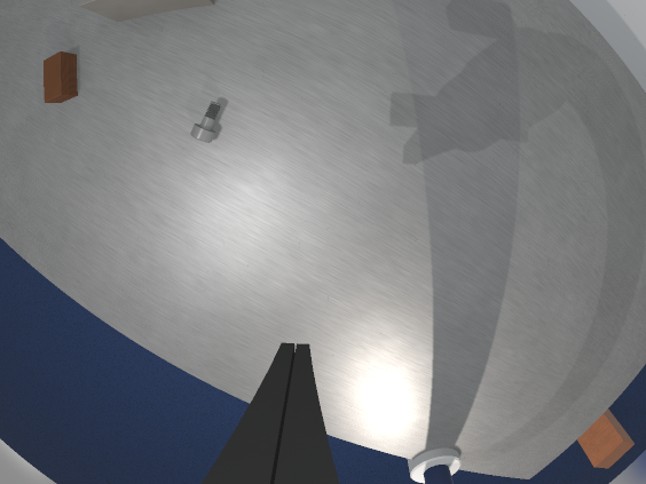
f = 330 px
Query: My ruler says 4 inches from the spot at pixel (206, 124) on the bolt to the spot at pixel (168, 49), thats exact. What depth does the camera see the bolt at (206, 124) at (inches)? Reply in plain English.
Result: 11.1 inches.
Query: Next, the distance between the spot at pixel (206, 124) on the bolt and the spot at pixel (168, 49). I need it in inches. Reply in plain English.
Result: Straight line: 4 inches.
